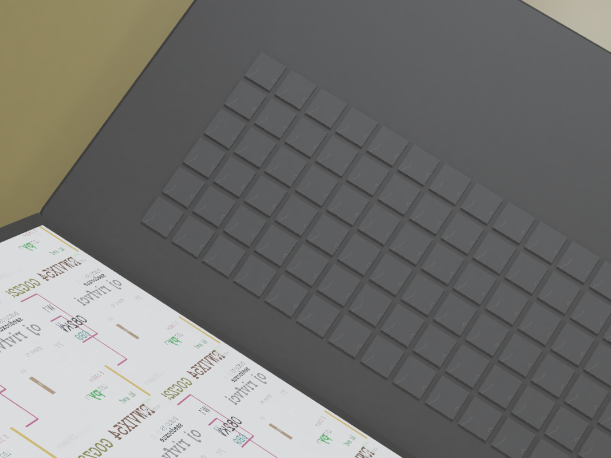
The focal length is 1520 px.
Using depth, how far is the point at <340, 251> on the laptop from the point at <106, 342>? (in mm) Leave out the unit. 140
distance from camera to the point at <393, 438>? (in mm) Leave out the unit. 746
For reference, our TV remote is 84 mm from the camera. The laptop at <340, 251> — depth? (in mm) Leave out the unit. 772
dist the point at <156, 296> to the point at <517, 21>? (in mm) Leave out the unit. 240
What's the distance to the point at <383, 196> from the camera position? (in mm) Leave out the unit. 779
